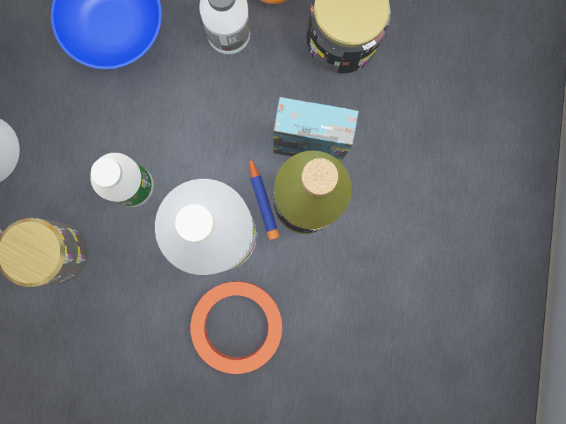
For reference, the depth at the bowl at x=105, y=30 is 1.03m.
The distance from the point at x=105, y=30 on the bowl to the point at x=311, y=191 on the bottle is 0.493m.
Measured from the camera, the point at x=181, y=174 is 1.024m away.
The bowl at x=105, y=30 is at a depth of 1.03m.
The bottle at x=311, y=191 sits 0.688m from the camera.
